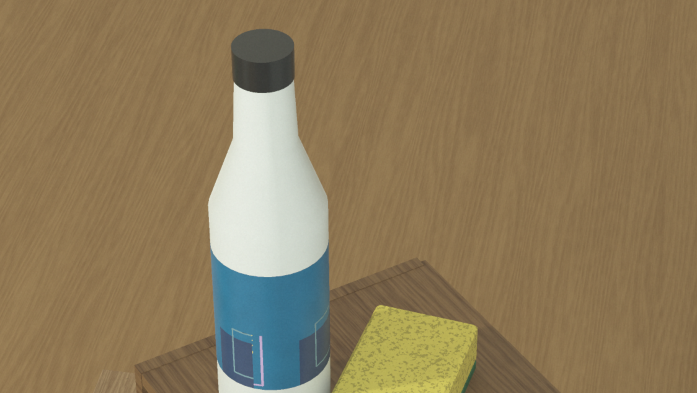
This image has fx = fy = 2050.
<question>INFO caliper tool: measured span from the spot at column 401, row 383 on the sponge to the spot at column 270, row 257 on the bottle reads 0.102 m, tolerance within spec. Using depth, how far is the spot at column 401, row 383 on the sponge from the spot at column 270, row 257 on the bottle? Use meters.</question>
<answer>0.102 m</answer>
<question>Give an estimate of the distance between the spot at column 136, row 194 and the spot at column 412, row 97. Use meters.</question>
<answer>0.501 m</answer>
